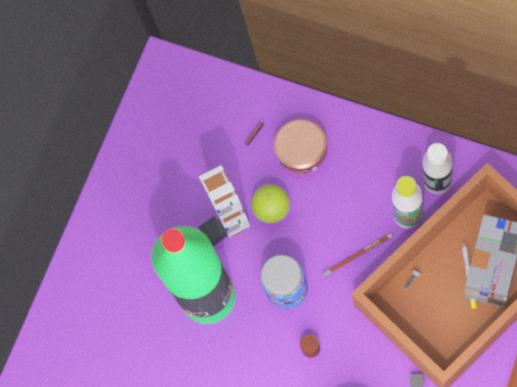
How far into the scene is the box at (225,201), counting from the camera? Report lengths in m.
It's 2.2 metres away.
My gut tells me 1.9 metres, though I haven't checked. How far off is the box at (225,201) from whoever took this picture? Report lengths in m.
2.2 metres or so.
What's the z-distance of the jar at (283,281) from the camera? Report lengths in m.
2.2 metres, roughly.
